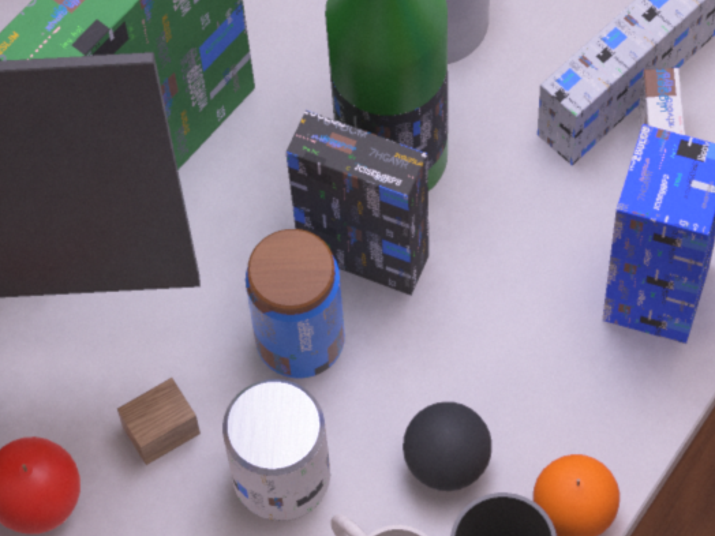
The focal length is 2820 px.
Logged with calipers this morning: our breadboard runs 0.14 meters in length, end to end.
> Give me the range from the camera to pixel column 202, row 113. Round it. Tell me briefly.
Around 2.2 meters.
